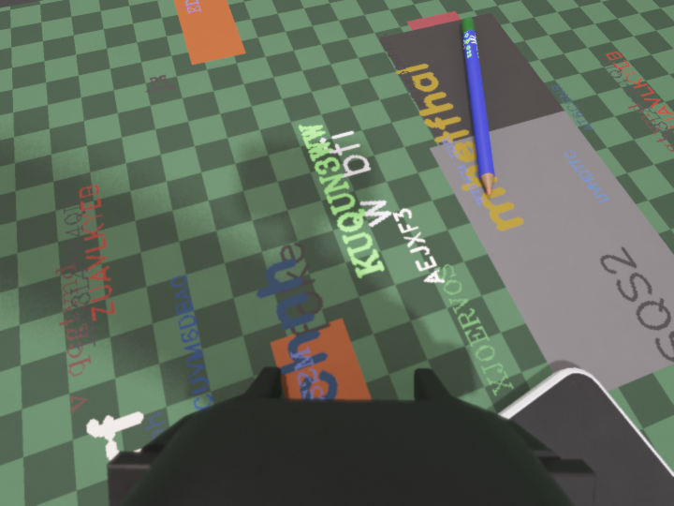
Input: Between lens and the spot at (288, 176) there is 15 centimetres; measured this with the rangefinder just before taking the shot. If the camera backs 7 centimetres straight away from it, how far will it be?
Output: That comes to 22 centimetres.
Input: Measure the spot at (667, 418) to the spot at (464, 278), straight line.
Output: It comes to 7 centimetres.
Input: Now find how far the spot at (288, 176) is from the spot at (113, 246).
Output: It comes to 7 centimetres.
